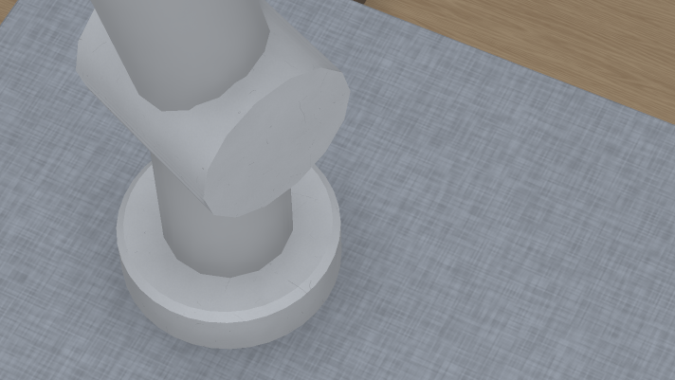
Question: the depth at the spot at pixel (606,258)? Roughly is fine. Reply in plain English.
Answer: The camera is 48 in from the spot at pixel (606,258).

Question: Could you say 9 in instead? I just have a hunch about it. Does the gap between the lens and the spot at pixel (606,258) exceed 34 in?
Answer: Yes.

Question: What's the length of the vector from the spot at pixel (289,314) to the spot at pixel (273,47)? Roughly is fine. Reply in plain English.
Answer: About 7 in, straight-line.

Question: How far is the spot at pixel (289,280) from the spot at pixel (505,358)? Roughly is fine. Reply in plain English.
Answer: That's roughly 5 in.

